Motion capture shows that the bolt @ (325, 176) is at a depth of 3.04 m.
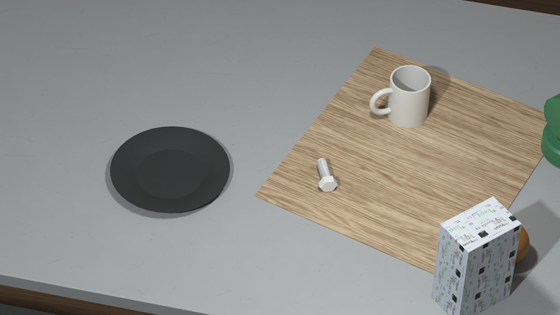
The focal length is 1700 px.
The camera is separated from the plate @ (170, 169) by 3.08 m.
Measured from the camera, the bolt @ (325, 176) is 3.04 m away.
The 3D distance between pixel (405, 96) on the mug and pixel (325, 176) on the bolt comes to 0.22 m.
